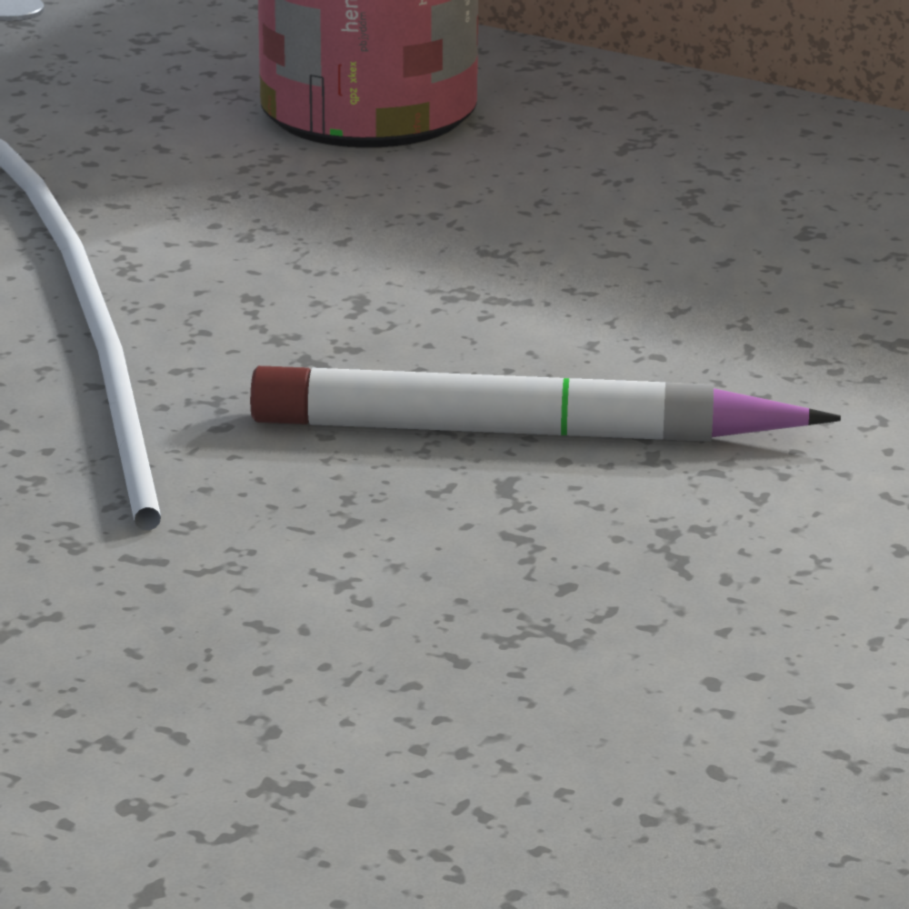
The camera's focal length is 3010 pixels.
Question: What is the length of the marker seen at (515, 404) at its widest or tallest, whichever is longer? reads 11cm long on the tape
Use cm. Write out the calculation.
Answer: Real size = 11.0 cm (as stated)
There's nothing to calculate: the length is 11.0 cm.
